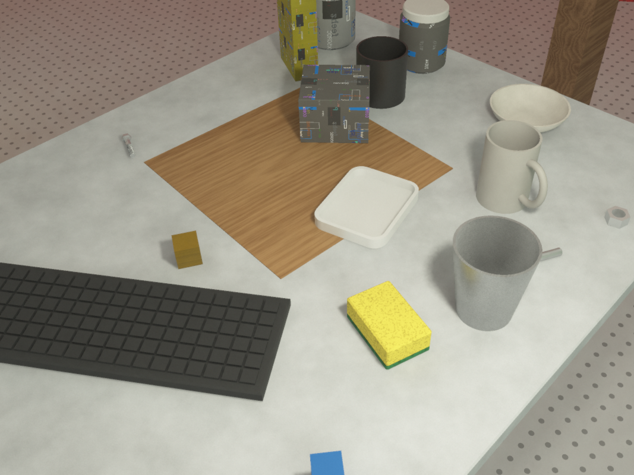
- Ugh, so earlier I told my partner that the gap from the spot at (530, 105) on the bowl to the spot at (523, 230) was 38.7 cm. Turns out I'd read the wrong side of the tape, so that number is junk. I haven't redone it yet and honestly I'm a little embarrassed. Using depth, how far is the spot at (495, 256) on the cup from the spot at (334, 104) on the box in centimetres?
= 33.9
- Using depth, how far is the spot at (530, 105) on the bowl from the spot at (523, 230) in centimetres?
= 40.5
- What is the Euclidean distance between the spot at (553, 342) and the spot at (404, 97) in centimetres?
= 50.2
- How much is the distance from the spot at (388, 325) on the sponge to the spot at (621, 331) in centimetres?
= 121.3
